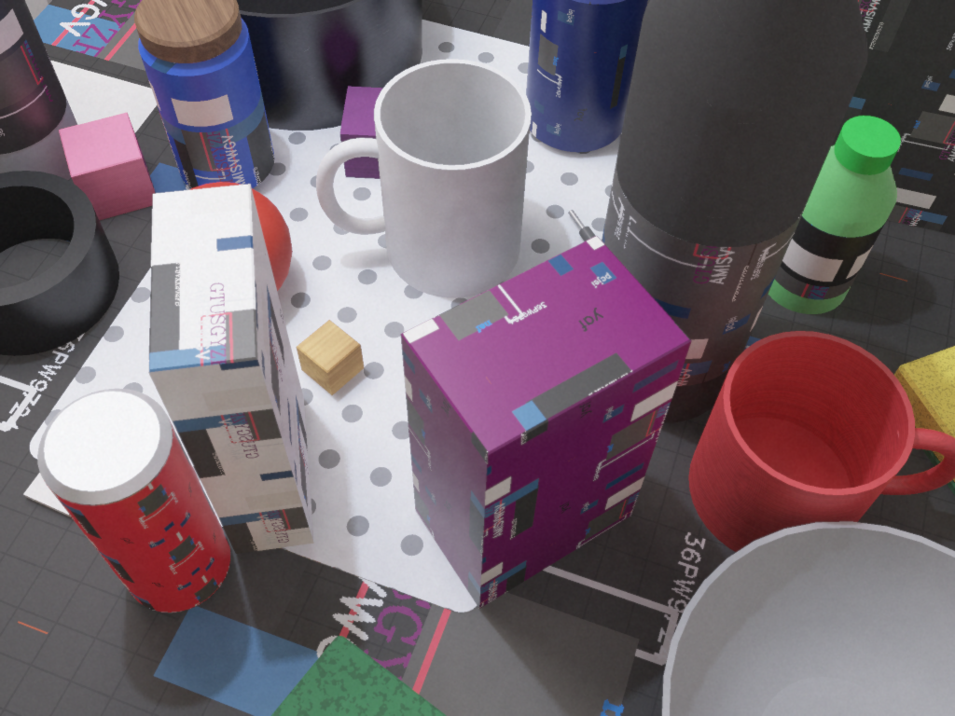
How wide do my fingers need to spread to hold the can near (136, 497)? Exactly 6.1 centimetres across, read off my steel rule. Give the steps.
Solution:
Physical span: about 6.1 cm (your figure)
Answer: 6.1 cm
